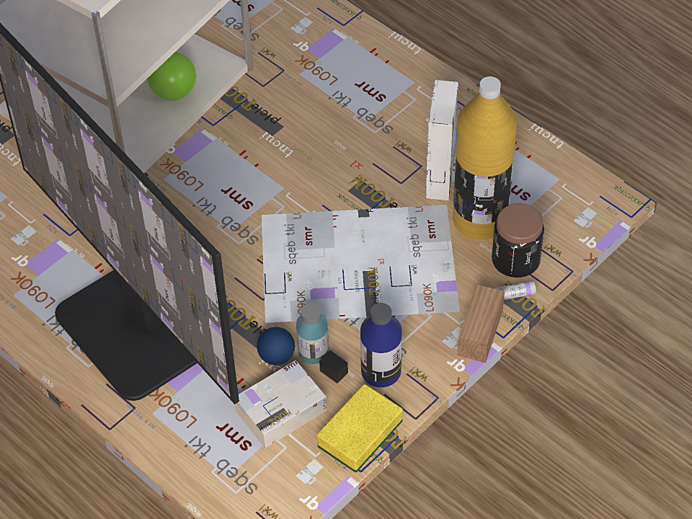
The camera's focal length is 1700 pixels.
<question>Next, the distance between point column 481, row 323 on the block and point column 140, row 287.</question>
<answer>1.7ft.</answer>
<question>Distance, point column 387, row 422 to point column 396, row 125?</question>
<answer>2ft.</answer>
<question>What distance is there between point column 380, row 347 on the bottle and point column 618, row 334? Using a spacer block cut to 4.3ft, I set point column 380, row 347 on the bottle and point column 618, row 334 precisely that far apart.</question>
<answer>4.3ft.</answer>
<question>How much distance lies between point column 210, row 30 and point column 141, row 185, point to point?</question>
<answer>2.8ft.</answer>
